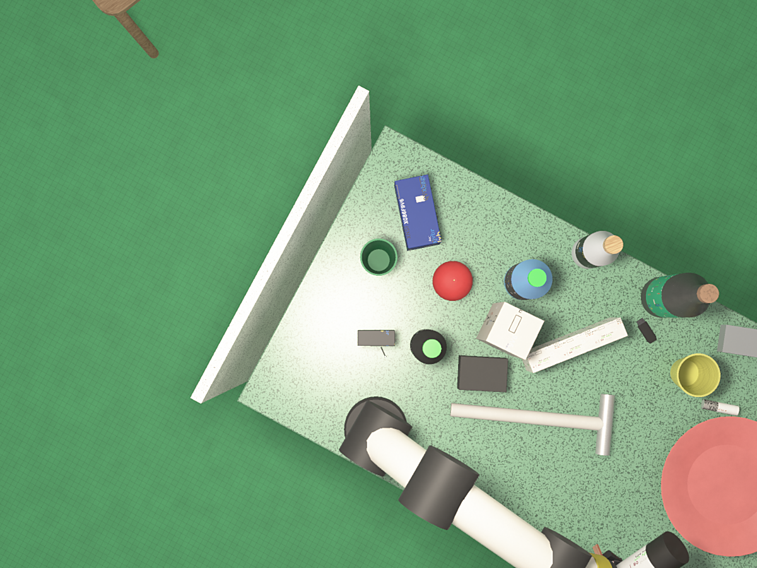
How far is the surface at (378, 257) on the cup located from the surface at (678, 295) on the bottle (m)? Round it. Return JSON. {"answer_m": 0.5}
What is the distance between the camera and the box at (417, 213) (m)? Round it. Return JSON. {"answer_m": 2}
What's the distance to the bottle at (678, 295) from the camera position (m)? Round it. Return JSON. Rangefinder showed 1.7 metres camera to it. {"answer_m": 1.7}
